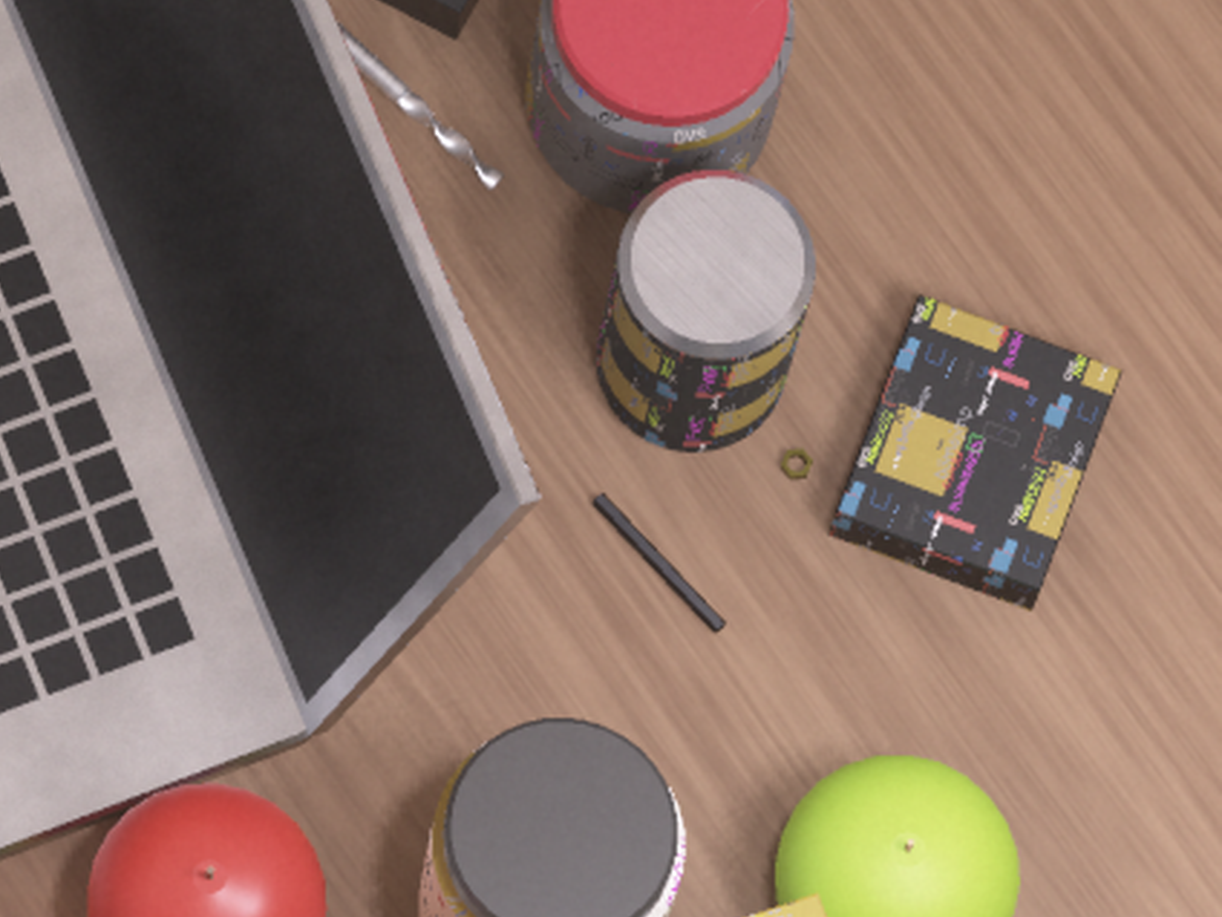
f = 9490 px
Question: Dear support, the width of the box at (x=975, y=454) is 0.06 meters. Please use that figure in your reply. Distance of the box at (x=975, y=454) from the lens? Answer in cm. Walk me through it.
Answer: Physical span ≈ 6.0 cm (as stated)
Edge pixels: (875, 415), (1077, 491)
Span in pixels = √((1077 − 875)² + (491 − 415)²) = 216 px
Distance = focal length × physical span / span in pixels = 9490 × 6.0 / 216 = 263.6 cm
